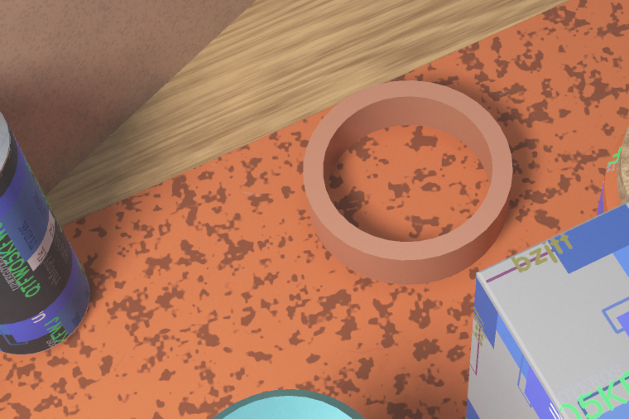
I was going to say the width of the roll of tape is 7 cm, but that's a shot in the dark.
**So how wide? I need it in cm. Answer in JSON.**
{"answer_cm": 9.2}

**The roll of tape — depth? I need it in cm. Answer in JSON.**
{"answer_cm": 61.2}

